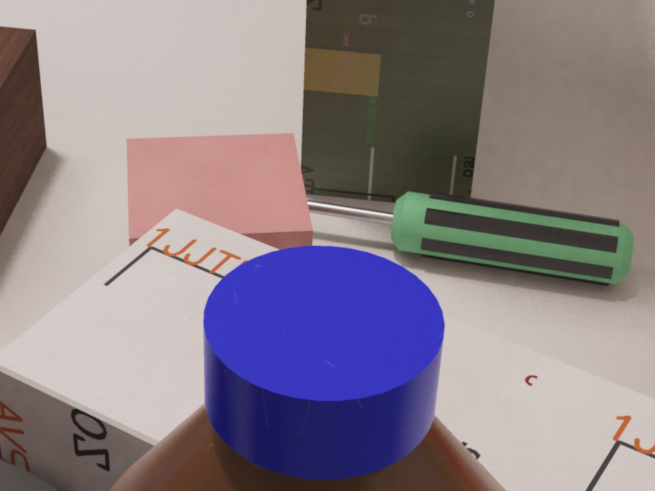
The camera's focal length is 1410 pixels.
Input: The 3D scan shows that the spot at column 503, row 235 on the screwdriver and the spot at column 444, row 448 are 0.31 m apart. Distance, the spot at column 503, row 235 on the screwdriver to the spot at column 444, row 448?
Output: 0.31 m.
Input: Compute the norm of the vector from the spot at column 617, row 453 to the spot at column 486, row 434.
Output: 0.033 m.
